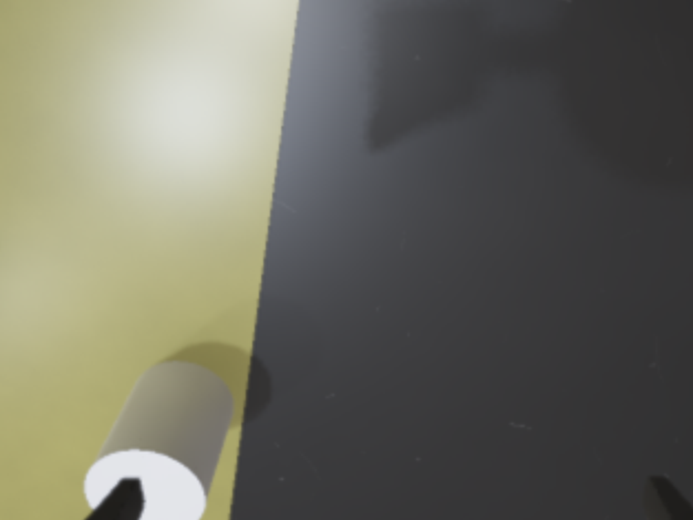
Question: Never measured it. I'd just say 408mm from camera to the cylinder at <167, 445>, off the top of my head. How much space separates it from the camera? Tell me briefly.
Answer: I'd estimate 258mm.

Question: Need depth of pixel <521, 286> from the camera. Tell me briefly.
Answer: It's roughly 276mm from the lens.

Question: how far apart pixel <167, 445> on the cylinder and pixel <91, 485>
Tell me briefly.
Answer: Looks like 32mm.

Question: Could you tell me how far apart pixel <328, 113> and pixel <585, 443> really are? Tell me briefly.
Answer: Roughly 185mm.

